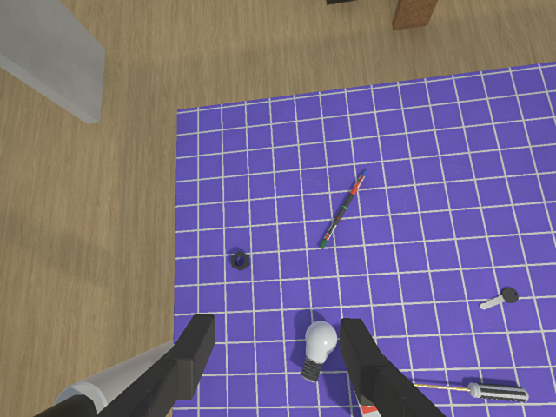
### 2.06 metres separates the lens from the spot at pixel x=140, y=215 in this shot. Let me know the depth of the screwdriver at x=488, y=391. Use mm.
532 millimeters.

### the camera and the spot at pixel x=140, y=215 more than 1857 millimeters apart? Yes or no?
Yes.

